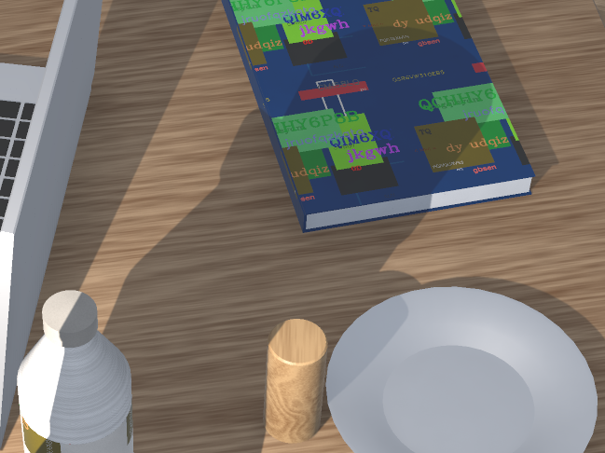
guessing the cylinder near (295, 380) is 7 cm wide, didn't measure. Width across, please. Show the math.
Distance ≈ 120.3 cm
Opposite edges: (265, 378), (323, 383)
Apparent size = √((323 - 265)² + (383 - 378)²) = 58 px
Focal length ≈ 1950 px
Real size = distance × apparent size / focal length = 120.3 × 58 / 1950 = 3.6 cm
